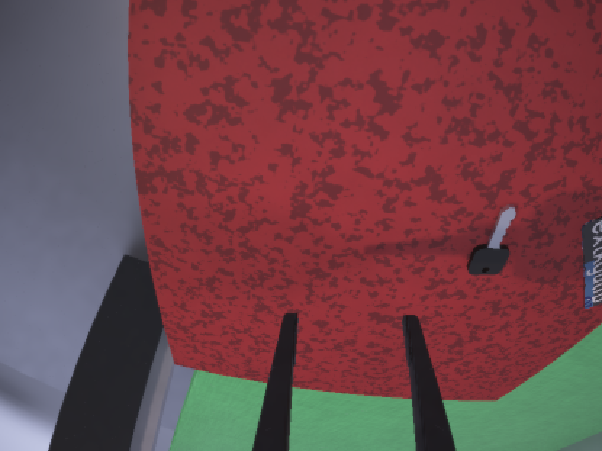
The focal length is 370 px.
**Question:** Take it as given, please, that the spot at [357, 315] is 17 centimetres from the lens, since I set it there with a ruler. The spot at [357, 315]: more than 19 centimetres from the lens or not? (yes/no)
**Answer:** No

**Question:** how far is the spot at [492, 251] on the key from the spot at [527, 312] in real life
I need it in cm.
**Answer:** 6

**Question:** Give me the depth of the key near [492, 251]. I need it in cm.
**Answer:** 13

